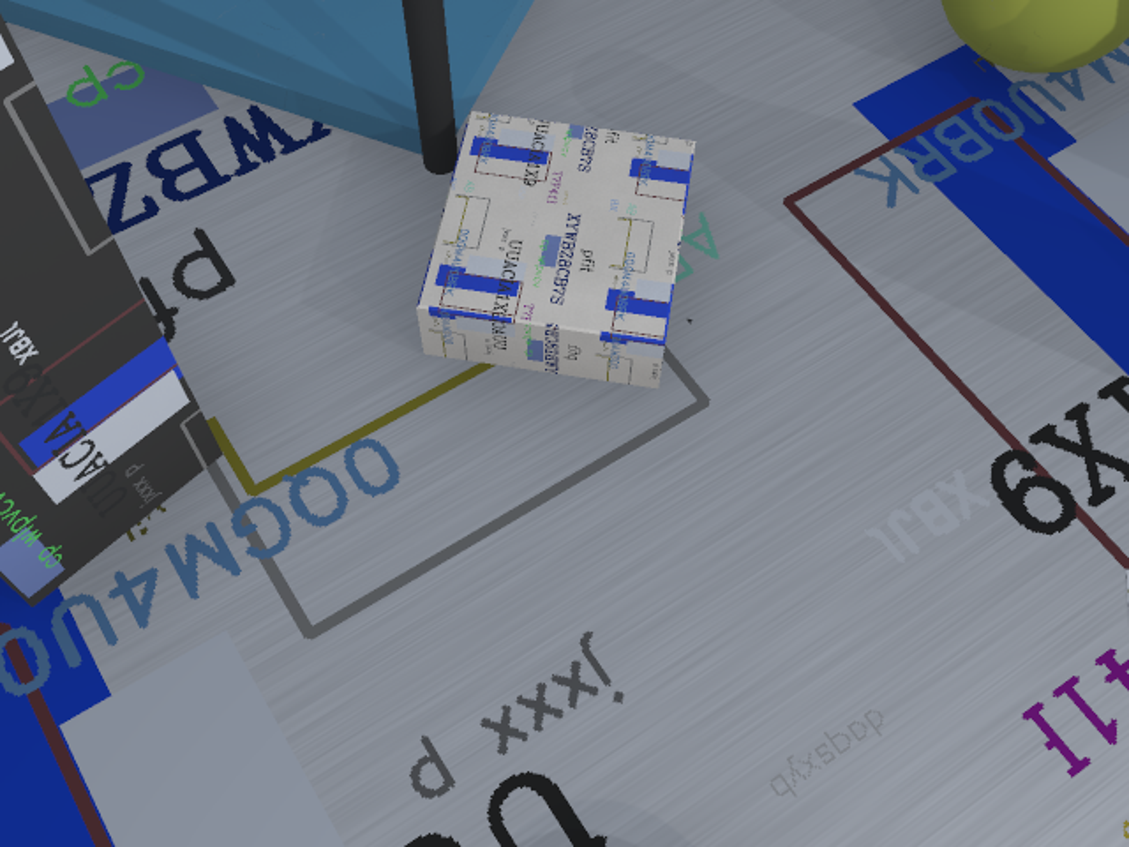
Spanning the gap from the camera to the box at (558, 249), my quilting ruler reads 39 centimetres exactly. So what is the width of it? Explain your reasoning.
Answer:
Depth ≈ 39.0 cm, as given
Edge pixels: (437, 229), (676, 265)
Size in the image = sqrt((676 - 437)^2 + (265 - 229)^2) = 242 px
Focal length ≈ 1220 px
Physical size = depth * size in the image / focal length = 39.0 * 242 / 1220 = 7.7 cm
